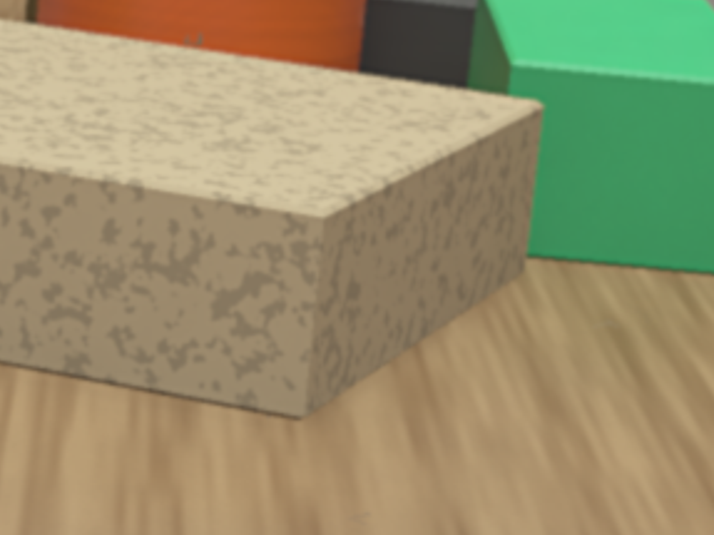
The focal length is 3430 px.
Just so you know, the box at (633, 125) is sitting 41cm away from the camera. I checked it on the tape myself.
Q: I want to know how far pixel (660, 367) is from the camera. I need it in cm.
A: 37
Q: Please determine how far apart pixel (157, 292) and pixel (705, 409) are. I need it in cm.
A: 6
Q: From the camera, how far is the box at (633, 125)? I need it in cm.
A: 41
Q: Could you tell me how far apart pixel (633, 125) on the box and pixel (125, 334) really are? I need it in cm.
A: 10
